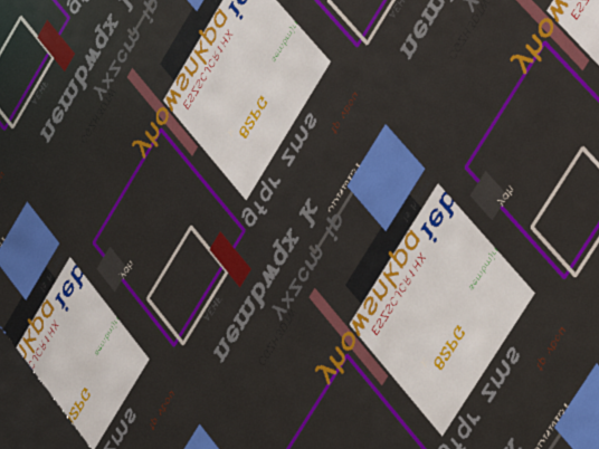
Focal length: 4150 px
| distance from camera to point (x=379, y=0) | 39.5 in. |
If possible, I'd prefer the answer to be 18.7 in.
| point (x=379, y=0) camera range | 39.5 in. |
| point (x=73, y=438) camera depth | 48.1 in. |
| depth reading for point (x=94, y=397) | 41.7 in. |
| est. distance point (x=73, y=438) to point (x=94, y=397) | 6.5 in. |
